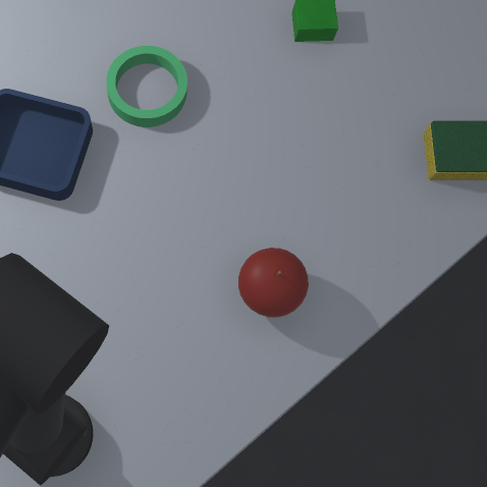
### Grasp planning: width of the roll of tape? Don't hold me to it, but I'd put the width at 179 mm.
97 mm

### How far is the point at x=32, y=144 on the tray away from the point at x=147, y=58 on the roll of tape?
177 mm

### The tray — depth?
868 mm

